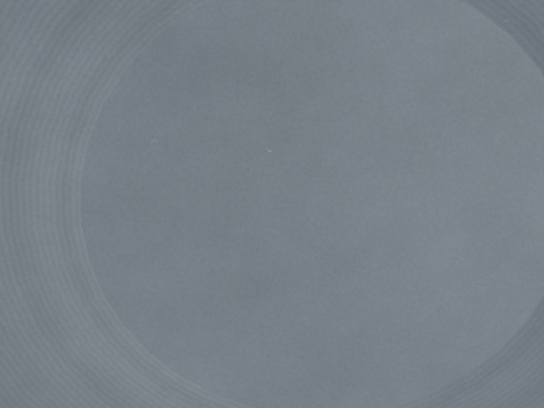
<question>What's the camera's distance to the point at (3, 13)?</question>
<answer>Looks like 8.5 inches.</answer>
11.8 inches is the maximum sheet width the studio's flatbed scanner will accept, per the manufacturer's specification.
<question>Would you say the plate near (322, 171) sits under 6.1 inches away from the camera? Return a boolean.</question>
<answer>False</answer>
